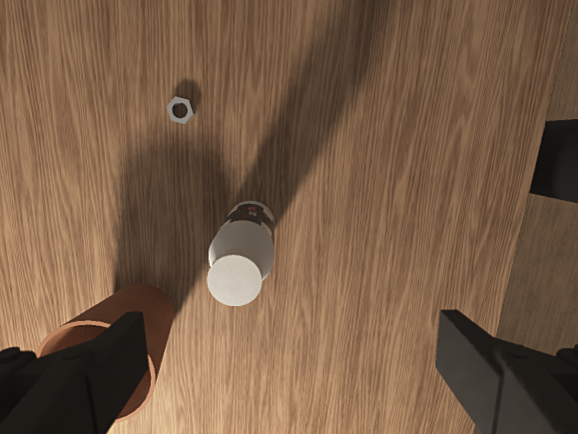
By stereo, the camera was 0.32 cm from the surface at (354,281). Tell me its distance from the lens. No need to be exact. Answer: That 0.32 cm doesn't fit this picture. I'd estimate 0.32 metres.
